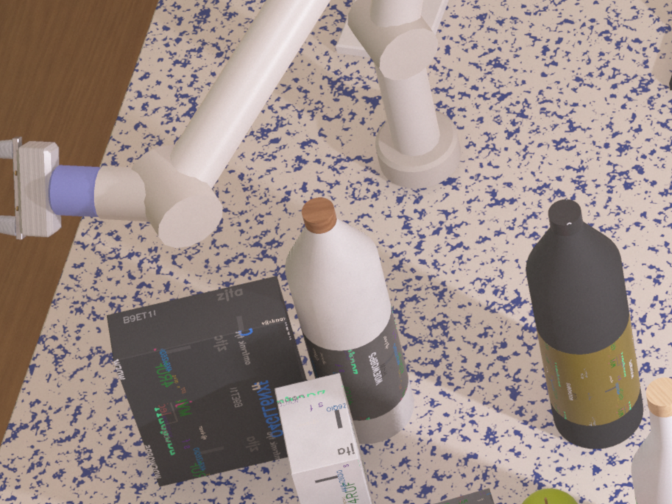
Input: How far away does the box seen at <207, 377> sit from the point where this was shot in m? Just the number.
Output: 3.02
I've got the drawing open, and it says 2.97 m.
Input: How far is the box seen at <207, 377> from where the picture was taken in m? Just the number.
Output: 2.97
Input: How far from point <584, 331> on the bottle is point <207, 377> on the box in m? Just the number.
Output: 0.35
